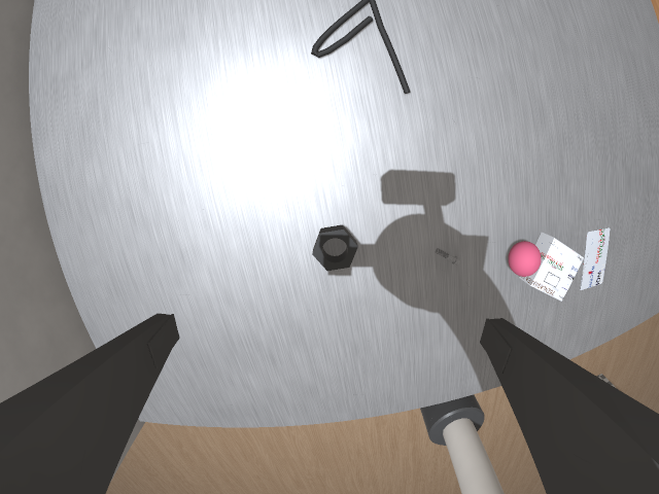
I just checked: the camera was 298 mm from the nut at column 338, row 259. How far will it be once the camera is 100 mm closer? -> 198 mm
